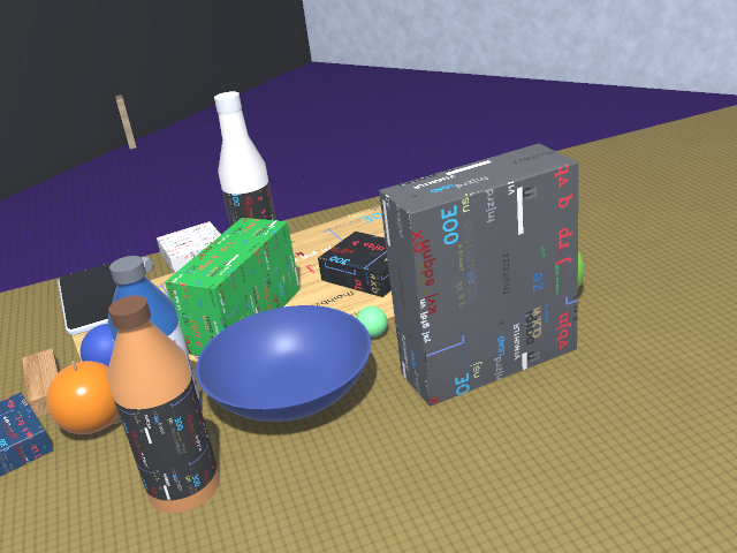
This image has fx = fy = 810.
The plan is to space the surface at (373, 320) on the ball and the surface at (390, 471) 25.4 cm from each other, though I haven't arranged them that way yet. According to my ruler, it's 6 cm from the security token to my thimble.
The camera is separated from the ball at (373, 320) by 88.2 cm.
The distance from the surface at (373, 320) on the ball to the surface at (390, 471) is 20.8 cm.
